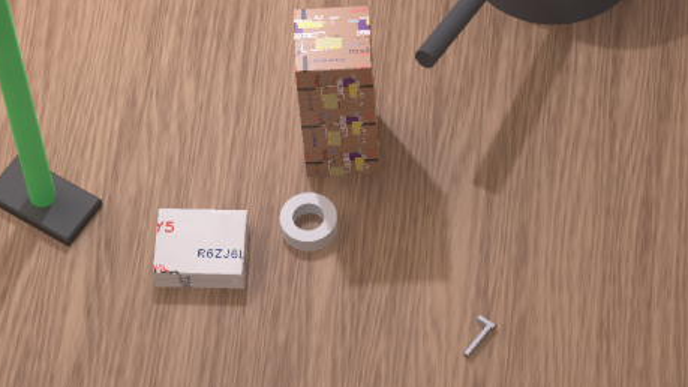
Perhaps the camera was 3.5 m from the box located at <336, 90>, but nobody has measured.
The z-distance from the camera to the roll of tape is 3.19 m.
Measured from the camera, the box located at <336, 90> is 3.08 m away.
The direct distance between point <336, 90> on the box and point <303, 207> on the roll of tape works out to 0.16 m.
